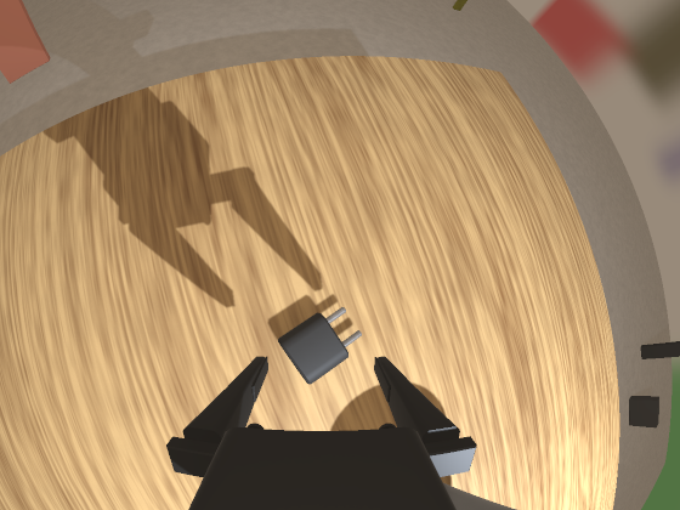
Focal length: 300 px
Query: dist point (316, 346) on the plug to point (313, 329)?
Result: 0.011 m
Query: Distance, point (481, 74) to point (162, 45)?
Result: 1.756 m
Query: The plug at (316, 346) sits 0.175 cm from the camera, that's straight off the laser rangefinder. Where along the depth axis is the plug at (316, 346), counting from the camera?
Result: About 0.175 m, going by the photo. Is 0.175 cm a typo?
